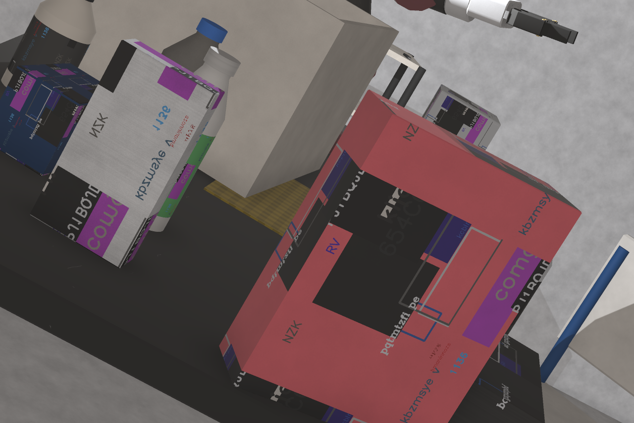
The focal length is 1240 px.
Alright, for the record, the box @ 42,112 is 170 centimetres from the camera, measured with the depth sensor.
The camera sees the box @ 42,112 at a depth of 170 centimetres.
